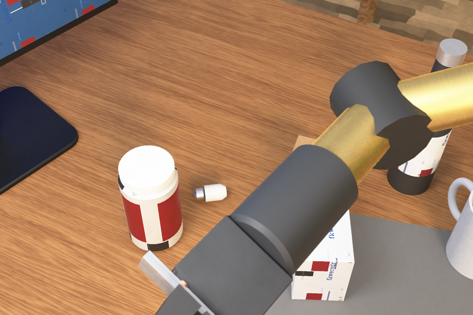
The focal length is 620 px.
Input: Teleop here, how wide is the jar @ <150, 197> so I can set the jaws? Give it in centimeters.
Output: 7
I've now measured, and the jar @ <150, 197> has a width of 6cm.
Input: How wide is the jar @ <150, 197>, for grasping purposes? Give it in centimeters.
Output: 6
